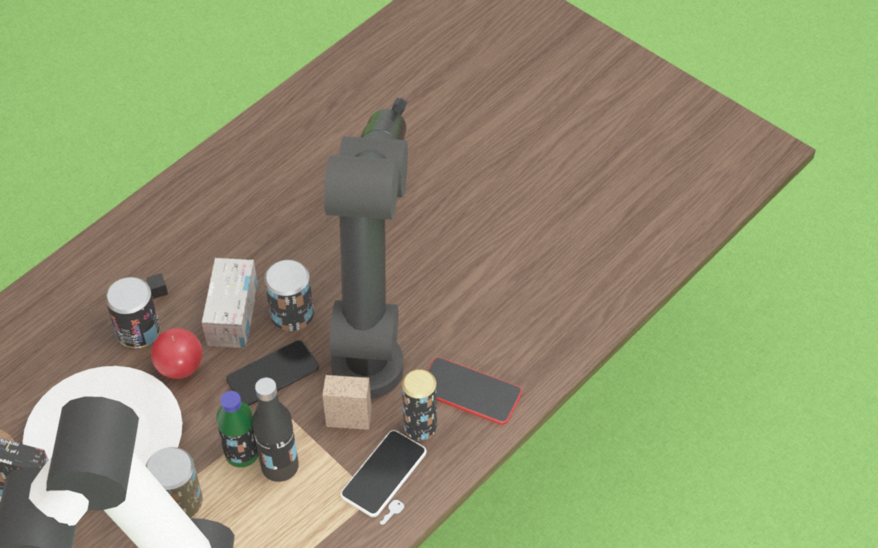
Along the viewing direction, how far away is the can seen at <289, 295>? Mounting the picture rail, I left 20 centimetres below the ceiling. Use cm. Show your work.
Actual span ≈ 7.2 cm
Endpoints: (267, 299), (310, 291)
Apparent span = √((310 − 267)² + (299 − 291)²) = 44 px
Focal length ≈ 1520 px
Distance from the camera = focal length × actual span / apparent span = 1520 × 7.2 / 44 = 248.7 cm
